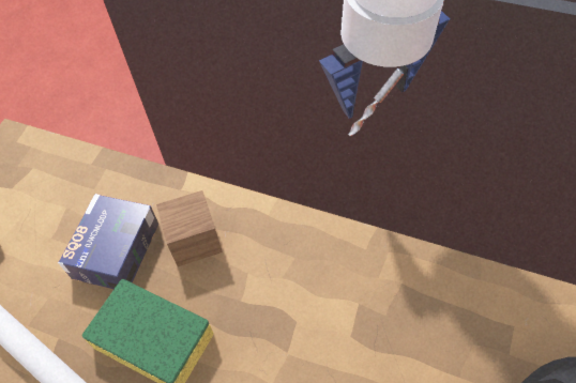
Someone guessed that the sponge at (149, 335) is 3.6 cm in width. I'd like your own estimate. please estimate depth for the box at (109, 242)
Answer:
The box at (109, 242) is at a depth of 56.3 cm.
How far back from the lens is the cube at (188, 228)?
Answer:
Measured from the camera, the cube at (188, 228) is 55.4 cm away.
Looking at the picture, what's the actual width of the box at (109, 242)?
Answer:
The width of the box at (109, 242) is 7.1 cm.
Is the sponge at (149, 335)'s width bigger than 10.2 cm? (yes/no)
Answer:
no
